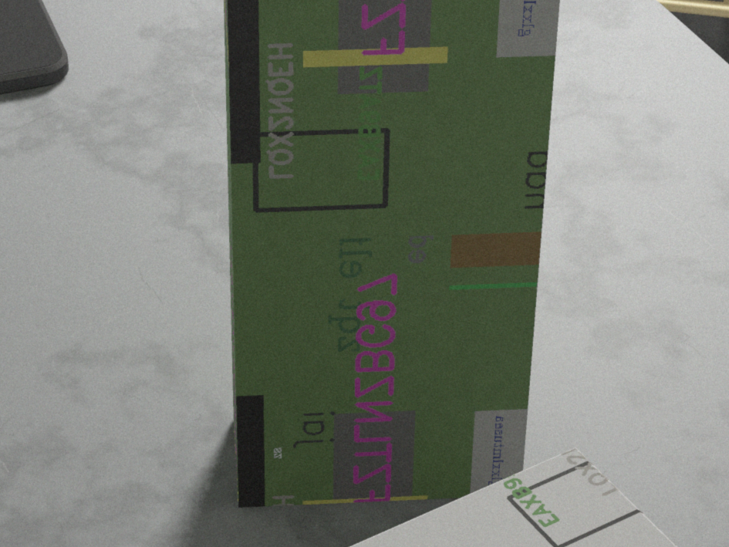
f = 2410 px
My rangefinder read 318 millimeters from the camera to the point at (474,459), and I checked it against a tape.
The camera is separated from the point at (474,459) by 318 millimeters.
